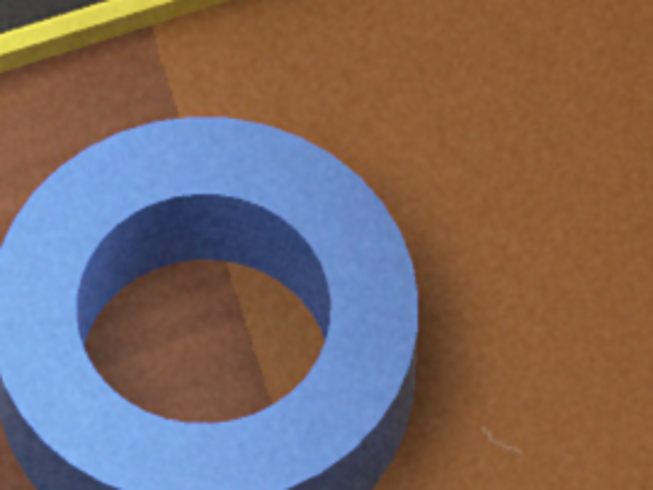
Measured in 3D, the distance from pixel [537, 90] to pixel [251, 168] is 4.7 centimetres.
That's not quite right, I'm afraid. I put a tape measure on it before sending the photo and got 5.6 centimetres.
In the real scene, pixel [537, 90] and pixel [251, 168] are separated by 5.6 centimetres, point to point.
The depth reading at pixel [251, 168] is 99.9 centimetres.
